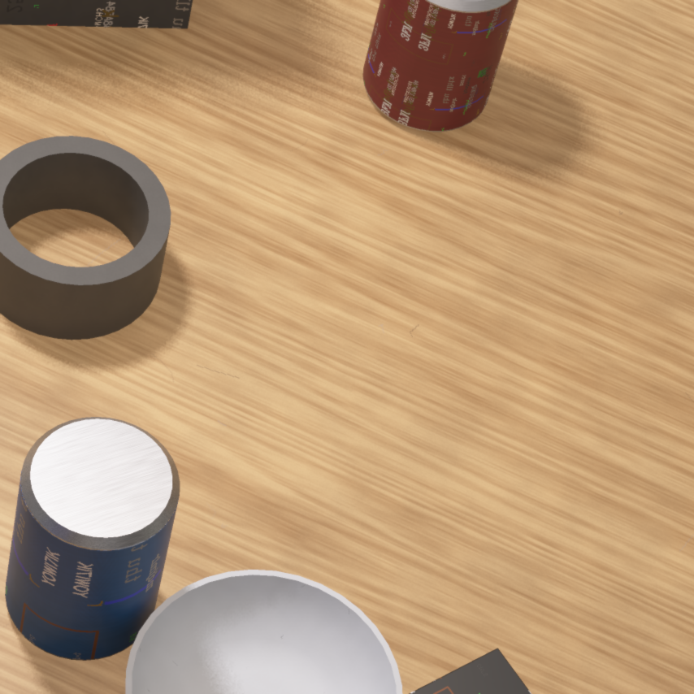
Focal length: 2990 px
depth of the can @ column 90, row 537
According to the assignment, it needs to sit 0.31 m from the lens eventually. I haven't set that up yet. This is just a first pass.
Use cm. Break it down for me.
Real size: about 7.3 cm
Opposite edges: (13, 522), (166, 555)
Size in the image = sqrt((166 - 13)^2 + (555 - 522)^2) = 157 px
Depth = focal length * real size / size in the image = 2990 * 7.3 / 157 = 139.0 cm
